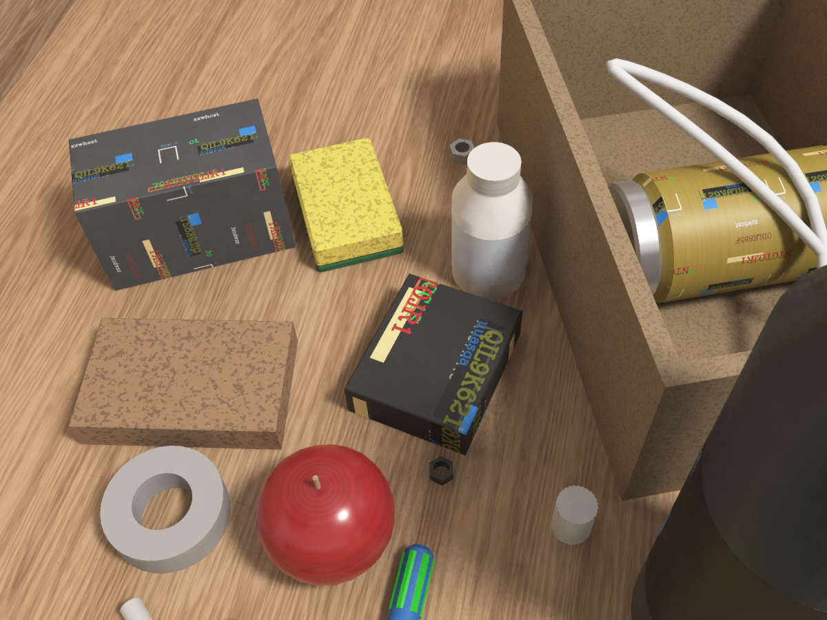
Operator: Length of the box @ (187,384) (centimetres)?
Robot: 11.9
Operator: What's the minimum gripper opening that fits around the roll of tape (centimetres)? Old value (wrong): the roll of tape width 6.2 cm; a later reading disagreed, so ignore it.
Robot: 6.3
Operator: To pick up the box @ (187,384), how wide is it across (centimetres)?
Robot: 7.6
